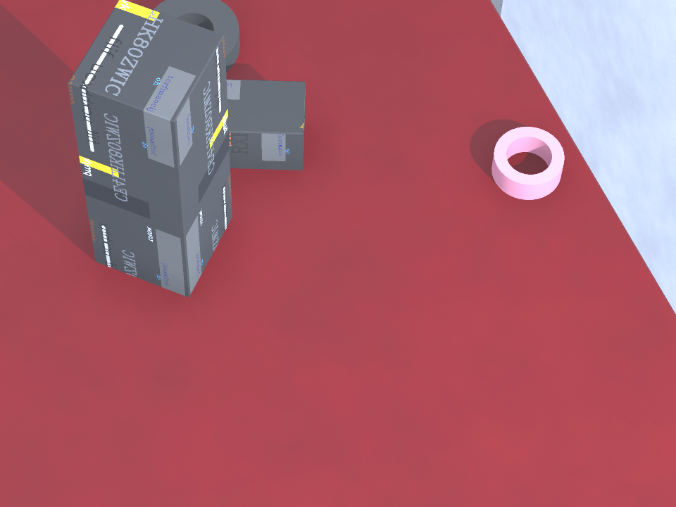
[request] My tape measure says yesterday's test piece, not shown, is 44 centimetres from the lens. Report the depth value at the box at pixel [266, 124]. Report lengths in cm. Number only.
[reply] 137
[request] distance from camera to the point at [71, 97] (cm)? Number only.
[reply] 120
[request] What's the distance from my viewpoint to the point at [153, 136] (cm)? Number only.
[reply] 120
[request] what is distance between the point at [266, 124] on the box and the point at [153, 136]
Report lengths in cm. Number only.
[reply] 19
